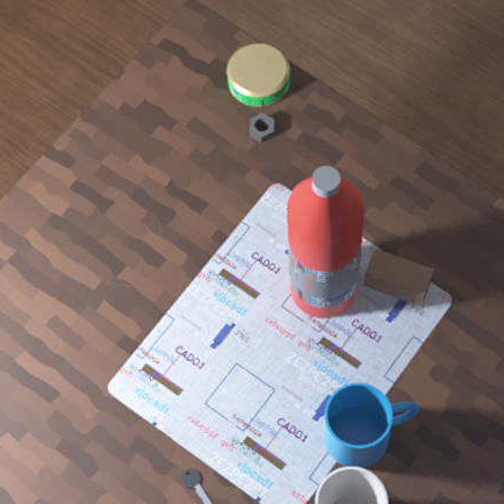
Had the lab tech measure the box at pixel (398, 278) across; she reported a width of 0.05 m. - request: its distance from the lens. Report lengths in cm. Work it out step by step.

Physical span ~ 5.0 cm (from the question)
Endpoints: (391, 295), (404, 260)
Span in the image = sqrt((404 - 391)**2 + (295 - 260)**2) = 37 px
Focal length ~ 1340 px
Distance from the camera = focal length * physical span / span in the image = 1340 * 5.0 / 37 = 181.1 cm
